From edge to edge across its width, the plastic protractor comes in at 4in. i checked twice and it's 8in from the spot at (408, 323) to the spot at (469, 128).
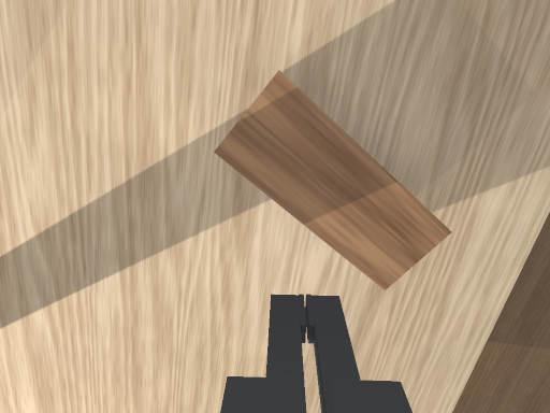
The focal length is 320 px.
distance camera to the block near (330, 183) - 8in
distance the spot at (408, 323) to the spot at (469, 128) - 8in
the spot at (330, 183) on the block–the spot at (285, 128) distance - 2in
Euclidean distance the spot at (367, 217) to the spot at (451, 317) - 8in
